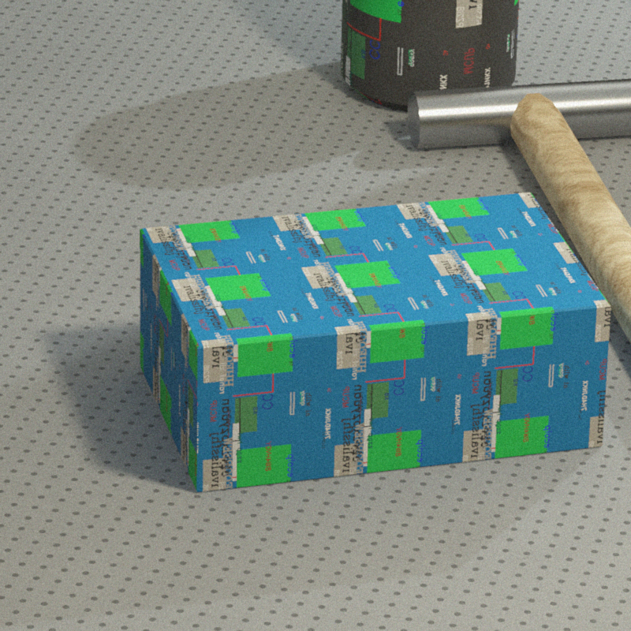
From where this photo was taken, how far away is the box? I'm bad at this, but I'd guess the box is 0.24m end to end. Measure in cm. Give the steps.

Actual size ≈ 19.7 cm
Opposite edges: (140, 363), (610, 319)
Apparent size = √((610 − 140)² + (363 − 319)²) = 472 px
Focal length ≈ 3730 px
Depth = focal length × actual size ÷ apparent size = 3730 × 19.7 ÷ 472 = 155.7 cm
